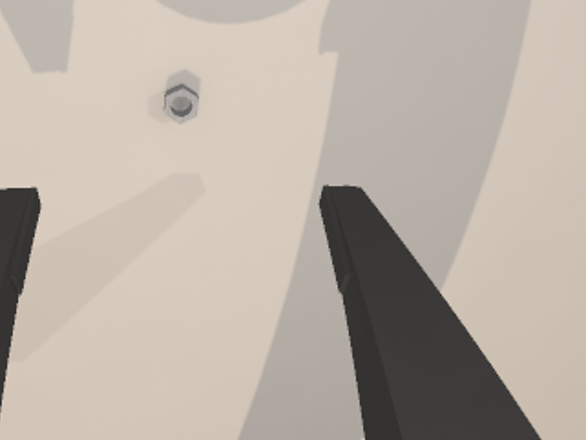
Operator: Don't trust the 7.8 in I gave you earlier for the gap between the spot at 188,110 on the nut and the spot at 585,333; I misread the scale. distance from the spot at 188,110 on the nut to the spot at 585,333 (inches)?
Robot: 9.6
